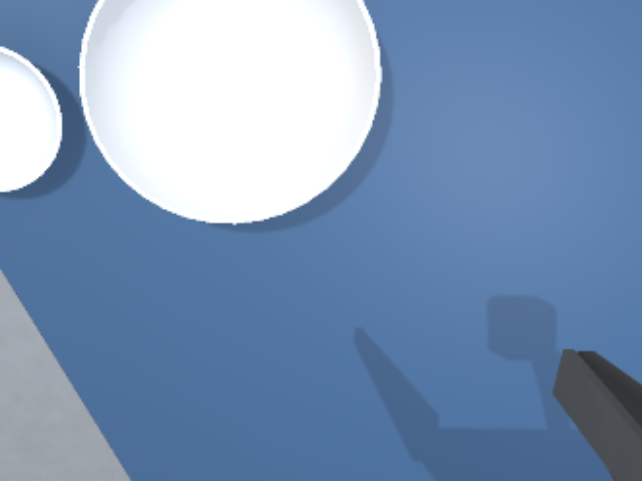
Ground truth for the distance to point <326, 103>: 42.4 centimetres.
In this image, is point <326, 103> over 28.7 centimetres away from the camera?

Yes.

